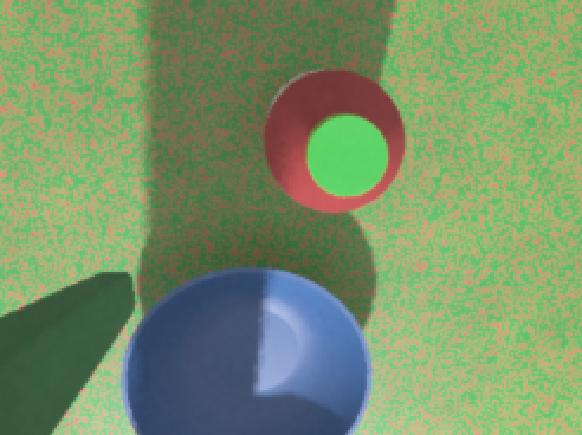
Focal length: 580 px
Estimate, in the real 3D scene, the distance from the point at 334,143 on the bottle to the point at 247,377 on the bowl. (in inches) 9
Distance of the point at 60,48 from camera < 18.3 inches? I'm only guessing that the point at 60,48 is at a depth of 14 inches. Yes.
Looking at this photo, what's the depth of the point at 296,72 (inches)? 13.8
